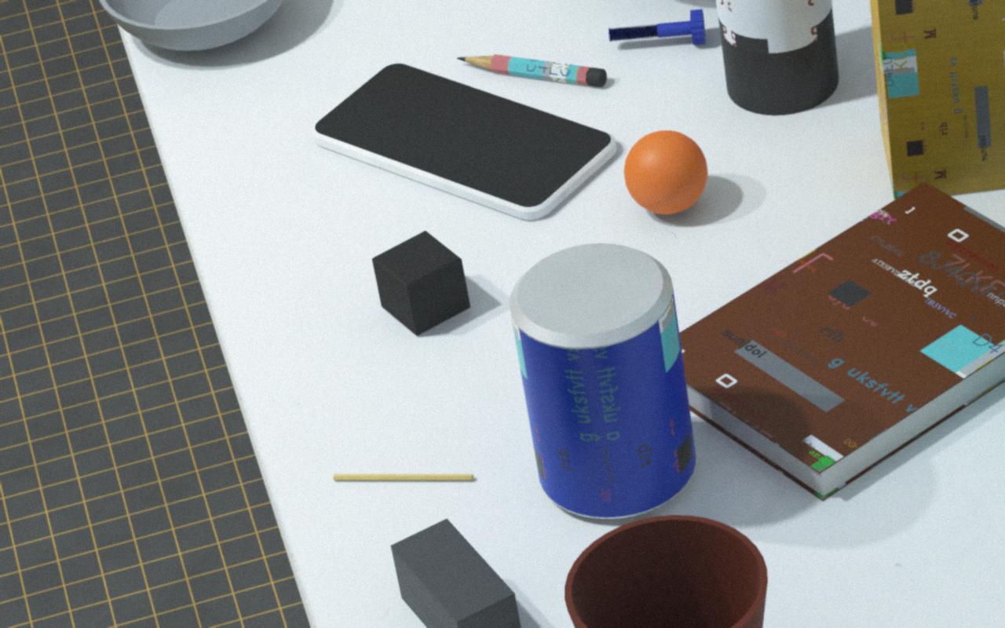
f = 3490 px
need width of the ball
4 cm
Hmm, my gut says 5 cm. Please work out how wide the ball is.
4 cm
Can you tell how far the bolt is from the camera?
189 cm
